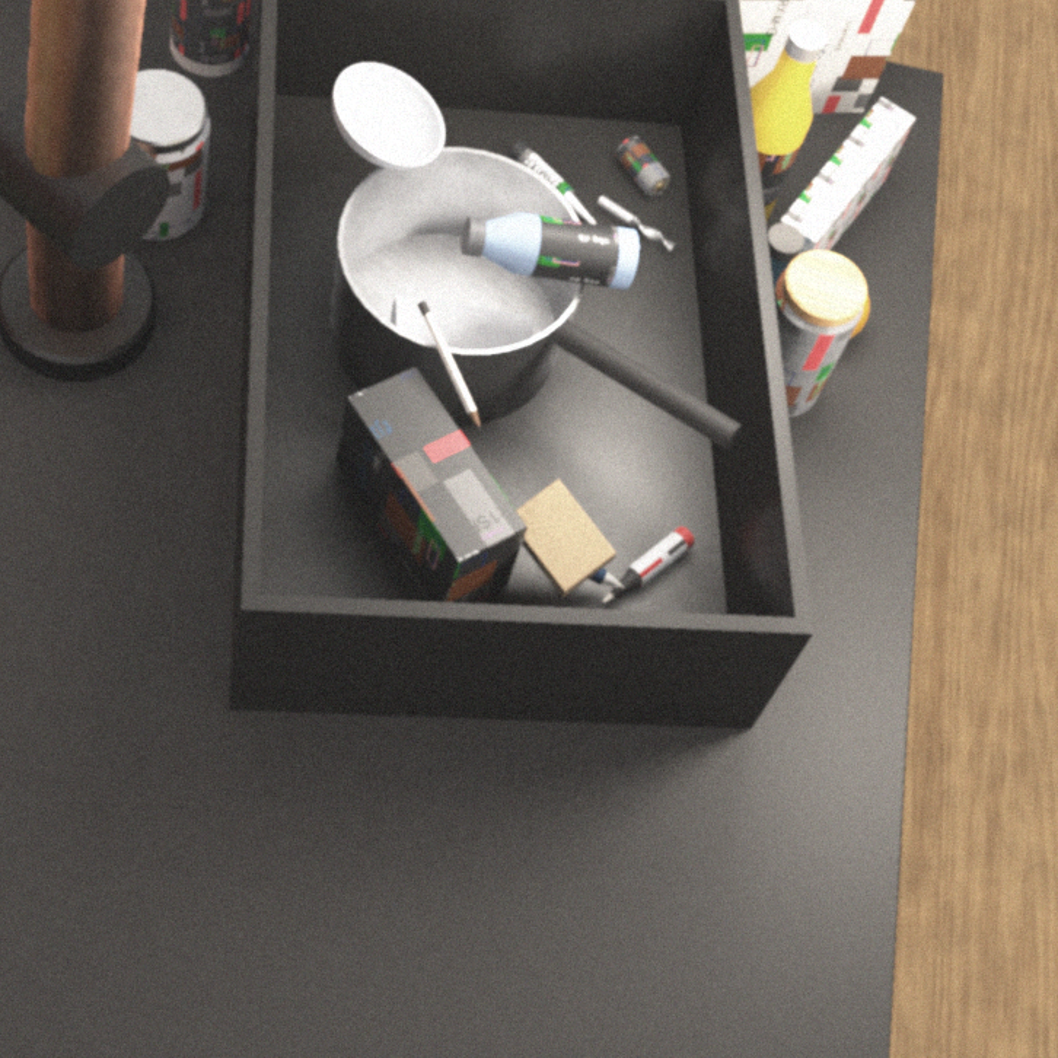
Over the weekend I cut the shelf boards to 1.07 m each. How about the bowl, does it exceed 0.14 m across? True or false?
False
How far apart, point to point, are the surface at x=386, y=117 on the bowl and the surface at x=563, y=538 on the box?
0.39 m
